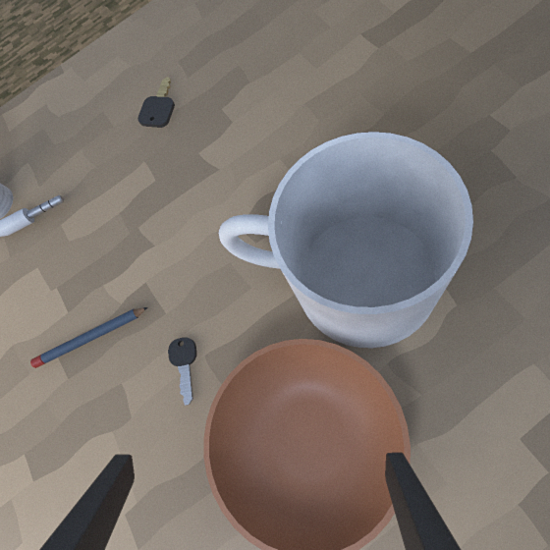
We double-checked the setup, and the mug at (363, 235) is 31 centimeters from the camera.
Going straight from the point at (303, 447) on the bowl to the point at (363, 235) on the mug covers 15 centimeters.
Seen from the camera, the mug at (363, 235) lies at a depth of 31 centimeters.
